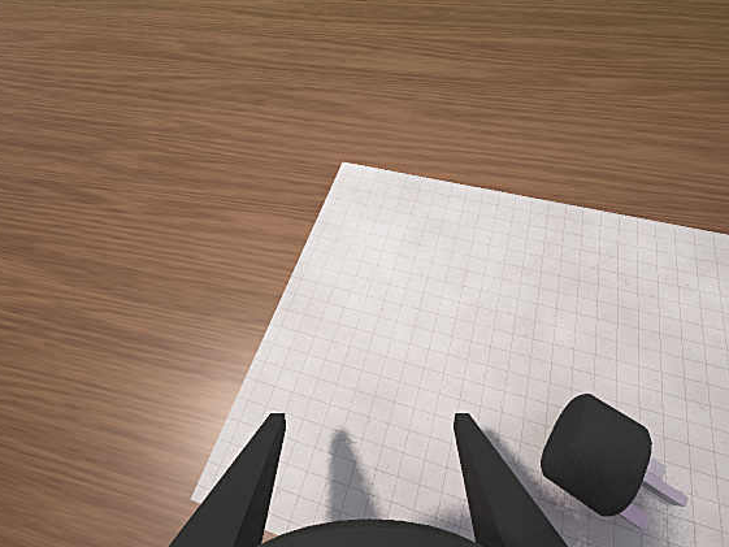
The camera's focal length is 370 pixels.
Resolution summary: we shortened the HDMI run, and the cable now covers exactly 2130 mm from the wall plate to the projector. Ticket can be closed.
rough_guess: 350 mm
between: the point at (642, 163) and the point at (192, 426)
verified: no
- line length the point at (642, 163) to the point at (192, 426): 318 mm
